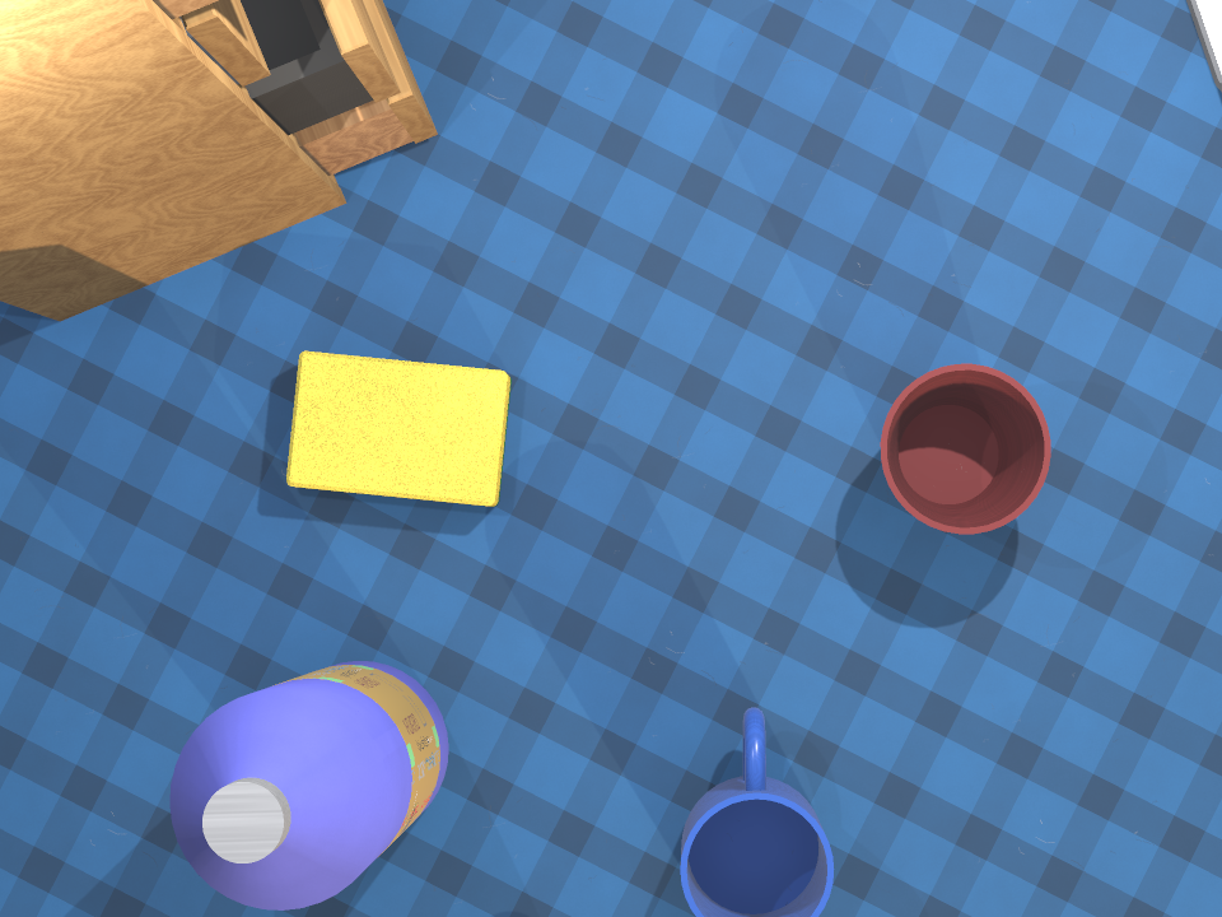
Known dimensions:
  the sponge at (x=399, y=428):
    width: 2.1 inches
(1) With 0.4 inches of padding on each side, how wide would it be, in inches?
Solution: 2.9 inches
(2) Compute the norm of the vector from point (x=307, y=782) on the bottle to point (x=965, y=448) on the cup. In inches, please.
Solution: 13.3 inches
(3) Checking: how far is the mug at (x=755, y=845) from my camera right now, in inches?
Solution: 38.3 inches
